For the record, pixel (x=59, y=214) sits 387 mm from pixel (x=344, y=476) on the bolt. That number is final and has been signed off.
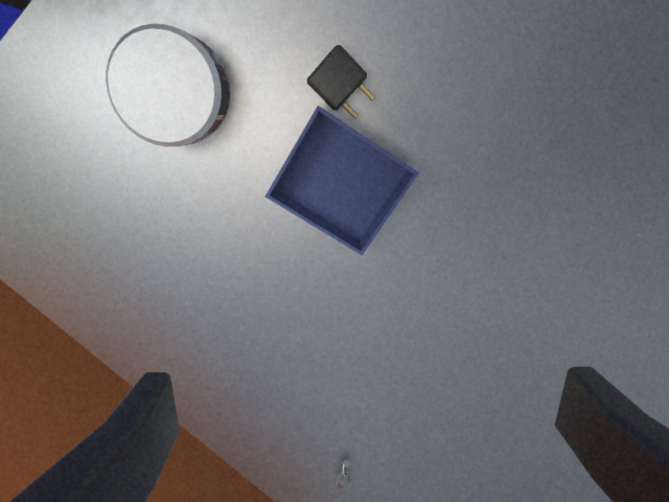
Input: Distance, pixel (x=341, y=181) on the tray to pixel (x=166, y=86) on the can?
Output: 152 mm
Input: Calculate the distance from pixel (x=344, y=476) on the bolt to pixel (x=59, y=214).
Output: 387 mm
